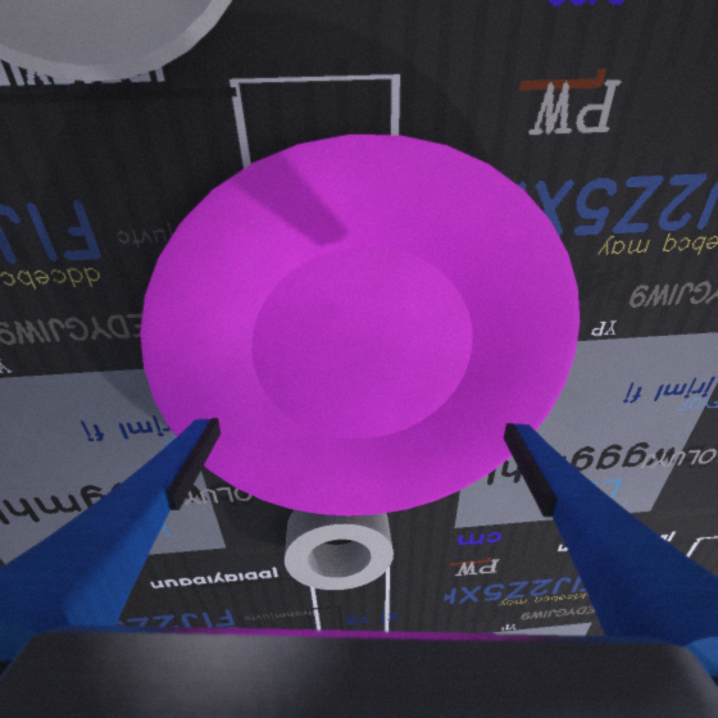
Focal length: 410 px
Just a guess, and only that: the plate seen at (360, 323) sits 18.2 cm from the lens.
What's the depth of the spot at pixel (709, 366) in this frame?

18.3 cm

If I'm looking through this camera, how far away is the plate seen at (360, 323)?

15.4 cm

